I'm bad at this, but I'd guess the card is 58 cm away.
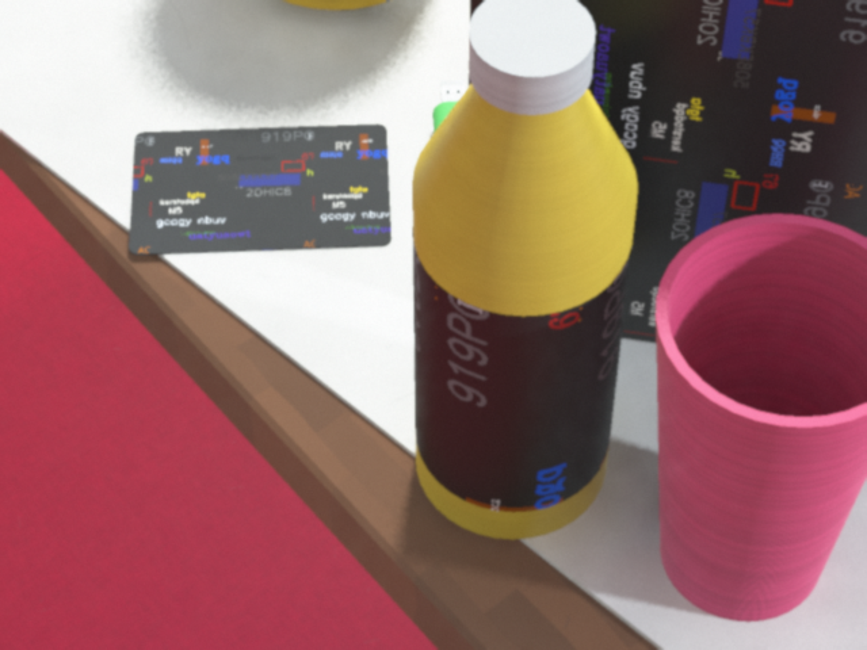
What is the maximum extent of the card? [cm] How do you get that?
Depth ≈ 72.2 cm
Edge pixels: (131, 193), (390, 184)
Apparent span = √((390 - 131)² + (193 - 184)²) = 259 px
Focal length ≈ 2160 px
Real span = depth · apparent span / focal length = 72.2 · 259 / 2160 = 8.7 cm
